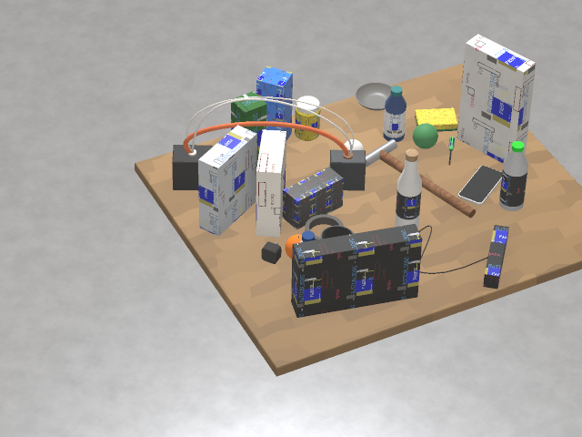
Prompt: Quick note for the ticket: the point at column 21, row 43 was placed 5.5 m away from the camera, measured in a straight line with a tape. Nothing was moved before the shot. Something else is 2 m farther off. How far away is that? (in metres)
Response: 7.5 m

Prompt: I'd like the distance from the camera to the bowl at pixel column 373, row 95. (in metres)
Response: 4.36 m

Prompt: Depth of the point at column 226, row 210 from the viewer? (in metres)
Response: 4.01 m

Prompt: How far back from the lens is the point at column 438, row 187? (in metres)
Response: 4.11 m

